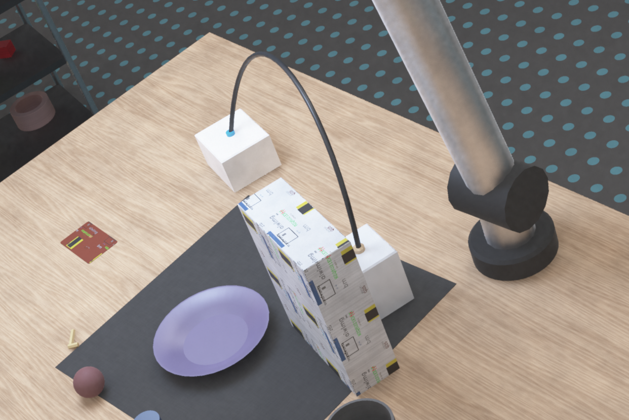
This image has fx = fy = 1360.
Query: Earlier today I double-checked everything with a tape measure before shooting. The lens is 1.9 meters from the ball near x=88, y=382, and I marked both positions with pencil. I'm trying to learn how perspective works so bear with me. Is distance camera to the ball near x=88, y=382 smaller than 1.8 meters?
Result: No
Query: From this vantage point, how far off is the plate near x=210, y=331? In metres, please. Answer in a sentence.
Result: That's 2 meters.
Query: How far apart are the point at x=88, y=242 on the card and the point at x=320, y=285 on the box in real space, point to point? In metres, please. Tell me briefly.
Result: 0.7 meters
